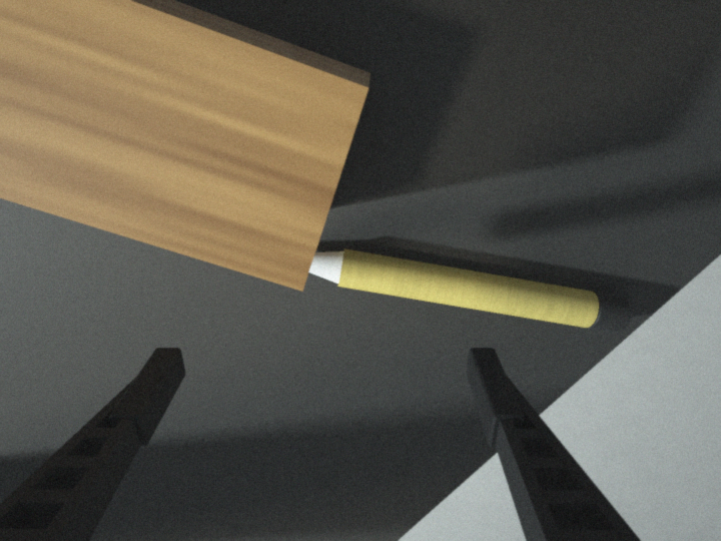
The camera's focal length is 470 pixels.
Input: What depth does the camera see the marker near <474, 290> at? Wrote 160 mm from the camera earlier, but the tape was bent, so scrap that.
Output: roughly 163 mm
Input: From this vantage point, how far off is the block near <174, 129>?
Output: roughly 94 mm
